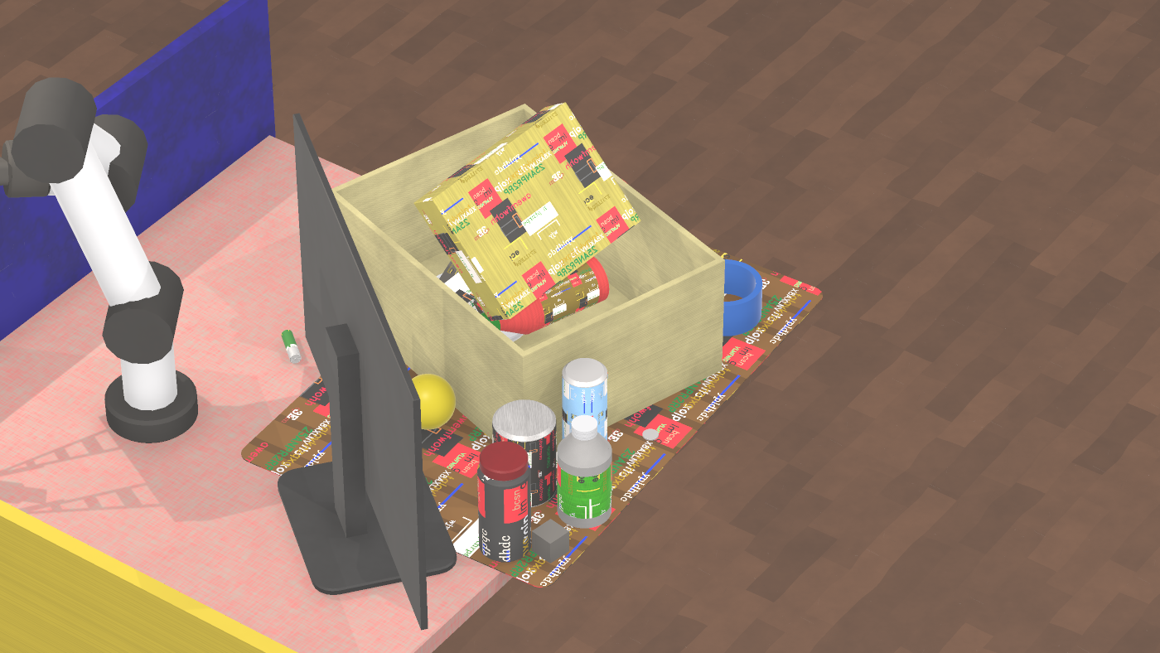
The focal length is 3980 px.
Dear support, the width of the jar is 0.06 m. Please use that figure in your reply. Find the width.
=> 0.06 m
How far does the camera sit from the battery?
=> 4.92 m
